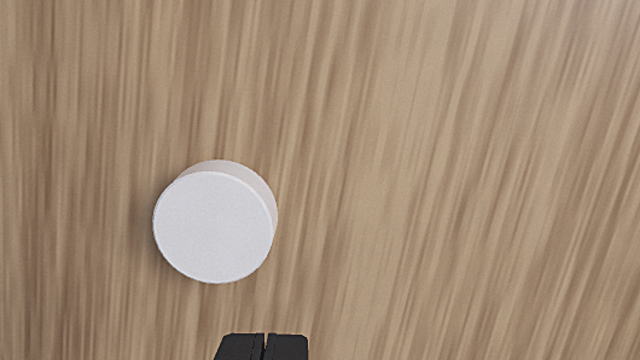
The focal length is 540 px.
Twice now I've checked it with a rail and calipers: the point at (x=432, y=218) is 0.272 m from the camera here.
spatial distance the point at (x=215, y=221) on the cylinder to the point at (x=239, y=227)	0.012 m
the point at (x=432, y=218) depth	0.272 m
